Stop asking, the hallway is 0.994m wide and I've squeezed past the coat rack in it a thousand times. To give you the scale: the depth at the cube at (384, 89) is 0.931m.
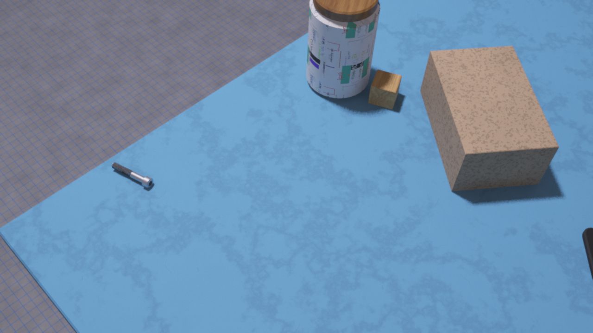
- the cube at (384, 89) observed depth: 0.931m.
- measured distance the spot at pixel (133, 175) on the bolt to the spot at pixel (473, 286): 0.464m.
